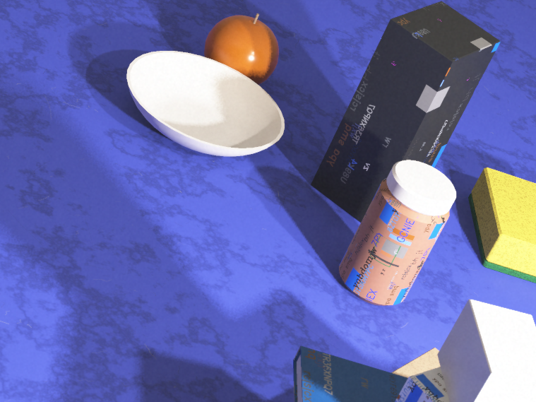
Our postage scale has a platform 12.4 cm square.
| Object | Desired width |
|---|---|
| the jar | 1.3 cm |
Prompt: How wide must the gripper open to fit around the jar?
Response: 6 cm.

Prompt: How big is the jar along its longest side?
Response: 12.1 cm.

